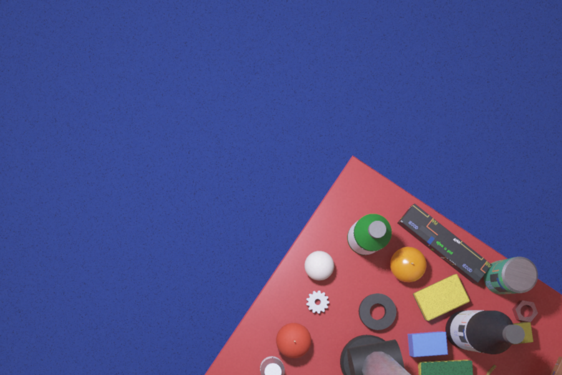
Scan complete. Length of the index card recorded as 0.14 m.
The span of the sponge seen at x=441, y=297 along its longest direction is 0.09 m.
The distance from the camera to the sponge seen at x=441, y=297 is 1.53 m.
